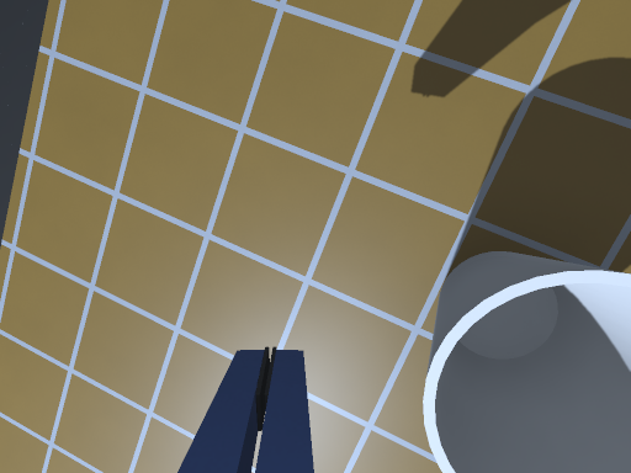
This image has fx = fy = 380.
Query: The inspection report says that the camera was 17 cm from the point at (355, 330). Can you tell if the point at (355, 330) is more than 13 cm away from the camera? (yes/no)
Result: Yes
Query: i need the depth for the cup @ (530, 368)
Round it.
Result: 14 cm from the camera.
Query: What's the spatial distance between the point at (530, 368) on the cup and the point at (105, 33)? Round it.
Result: It comes to 23 cm.
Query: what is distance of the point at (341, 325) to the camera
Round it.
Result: It's 17 cm away.
